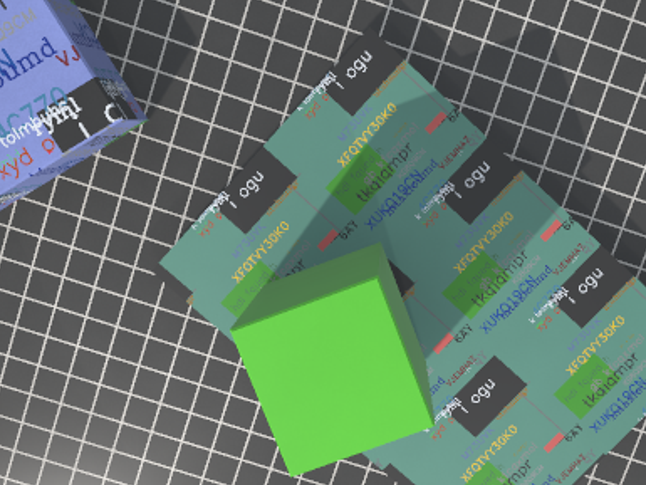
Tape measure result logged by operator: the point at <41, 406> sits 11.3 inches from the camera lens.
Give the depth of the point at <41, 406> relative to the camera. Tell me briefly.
You said it's 11.3 inches.
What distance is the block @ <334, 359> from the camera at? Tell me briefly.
The camera is 7.9 inches from the block @ <334, 359>.
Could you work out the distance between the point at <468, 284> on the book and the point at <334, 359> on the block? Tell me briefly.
Straight line: 2.9 inches.
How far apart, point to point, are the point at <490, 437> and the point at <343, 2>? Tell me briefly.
6.7 inches
